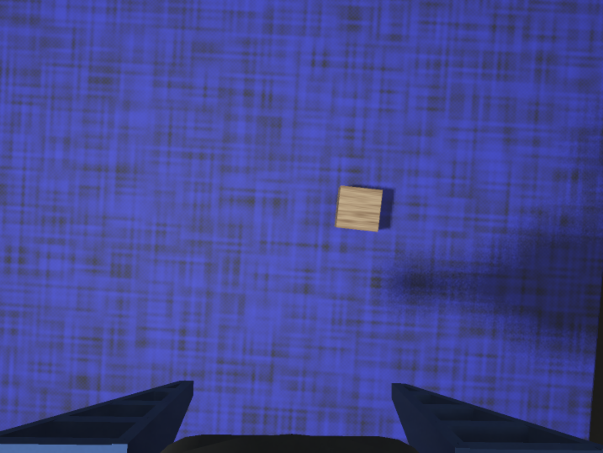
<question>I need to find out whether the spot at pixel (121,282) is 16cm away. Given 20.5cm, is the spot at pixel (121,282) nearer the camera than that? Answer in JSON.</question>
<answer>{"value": false}</answer>
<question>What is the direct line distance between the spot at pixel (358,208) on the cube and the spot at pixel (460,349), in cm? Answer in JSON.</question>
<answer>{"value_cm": 14}</answer>
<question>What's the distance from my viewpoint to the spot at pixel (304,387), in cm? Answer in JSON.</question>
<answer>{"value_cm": 37.8}</answer>
